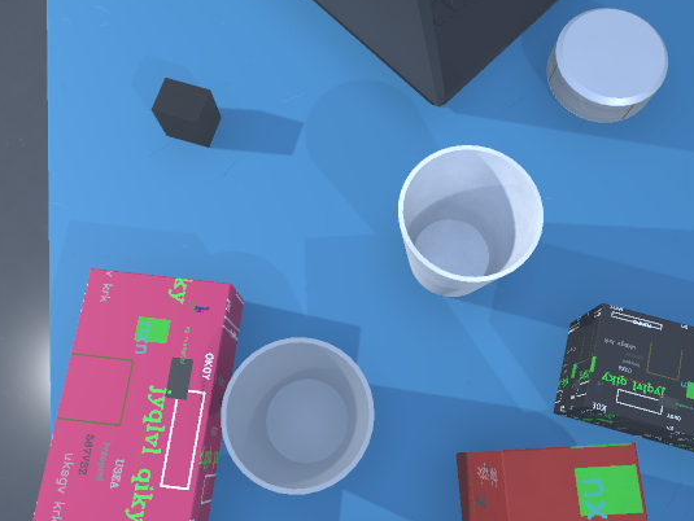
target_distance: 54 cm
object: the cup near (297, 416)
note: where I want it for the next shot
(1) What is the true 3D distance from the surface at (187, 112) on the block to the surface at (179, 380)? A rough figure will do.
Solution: 19 cm
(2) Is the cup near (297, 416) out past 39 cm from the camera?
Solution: Yes
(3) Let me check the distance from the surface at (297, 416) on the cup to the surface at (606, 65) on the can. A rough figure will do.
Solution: 34 cm
